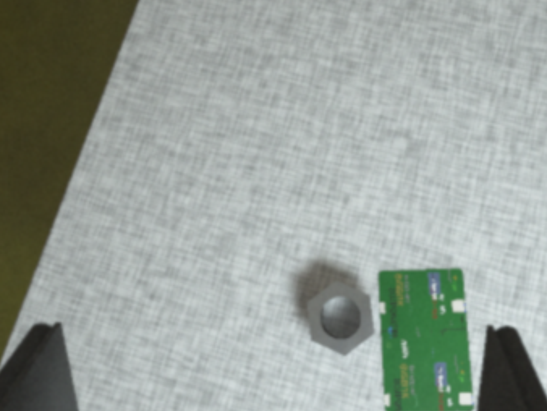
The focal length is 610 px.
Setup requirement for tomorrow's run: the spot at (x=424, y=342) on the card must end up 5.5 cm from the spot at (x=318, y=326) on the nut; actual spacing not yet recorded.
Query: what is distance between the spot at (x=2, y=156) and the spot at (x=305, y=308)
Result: About 104.2 cm
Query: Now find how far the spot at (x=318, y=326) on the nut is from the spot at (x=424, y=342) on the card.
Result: About 6.9 cm
